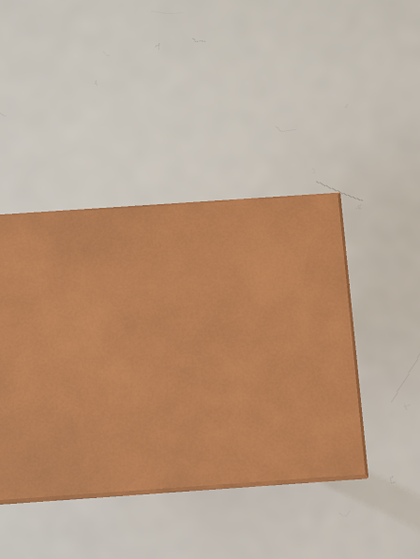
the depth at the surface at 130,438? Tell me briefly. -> Looks like 274 millimeters.
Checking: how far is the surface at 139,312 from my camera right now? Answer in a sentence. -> The depth is 284 millimeters.
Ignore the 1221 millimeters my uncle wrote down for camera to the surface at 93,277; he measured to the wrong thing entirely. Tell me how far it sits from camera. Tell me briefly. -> Close to 287 millimeters.
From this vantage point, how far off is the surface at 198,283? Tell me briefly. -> Maybe 286 millimeters.
